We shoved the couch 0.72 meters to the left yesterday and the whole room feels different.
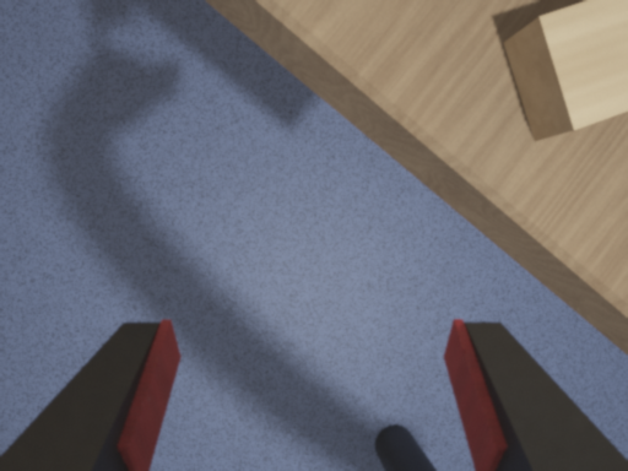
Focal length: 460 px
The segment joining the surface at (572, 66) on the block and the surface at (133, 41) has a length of 1.009 meters.
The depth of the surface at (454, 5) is 0.108 meters.
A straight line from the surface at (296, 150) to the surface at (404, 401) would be 0.61 meters long.
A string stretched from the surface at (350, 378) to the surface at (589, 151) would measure 0.961 meters.
